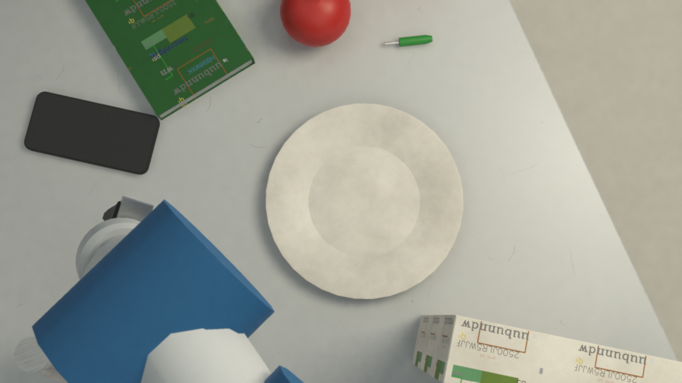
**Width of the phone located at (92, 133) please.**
6.9 centimeters

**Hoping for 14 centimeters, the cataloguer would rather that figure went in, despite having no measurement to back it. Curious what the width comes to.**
6.9 centimeters

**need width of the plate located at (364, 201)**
22 centimeters

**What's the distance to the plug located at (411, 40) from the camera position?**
102.1 centimeters

